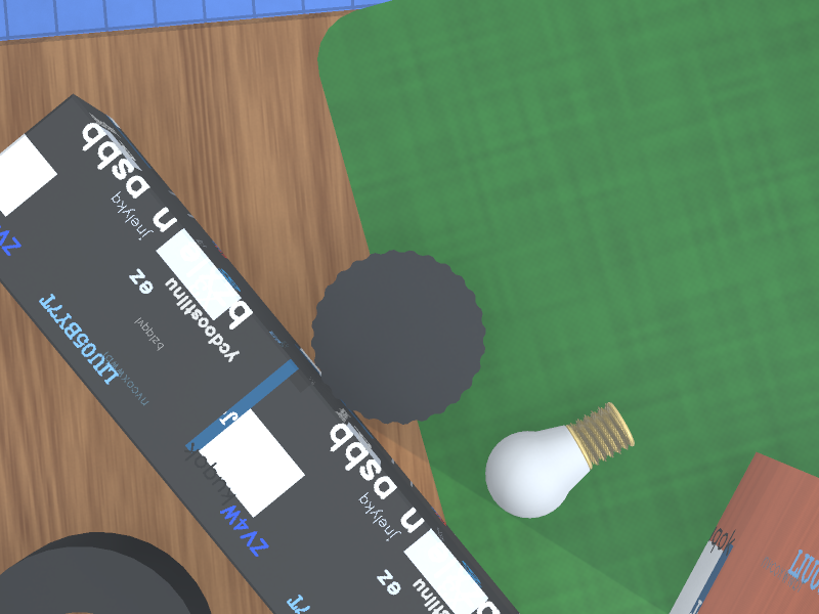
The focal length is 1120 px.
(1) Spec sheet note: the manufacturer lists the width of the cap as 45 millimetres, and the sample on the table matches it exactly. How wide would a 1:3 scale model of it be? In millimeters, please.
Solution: 15 millimetres
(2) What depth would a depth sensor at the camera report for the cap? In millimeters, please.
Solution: Roughly 297 millimetres
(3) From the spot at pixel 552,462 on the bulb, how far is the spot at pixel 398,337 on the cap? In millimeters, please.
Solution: Roughly 52 millimetres
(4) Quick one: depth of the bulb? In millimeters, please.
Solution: Roughly 295 millimetres
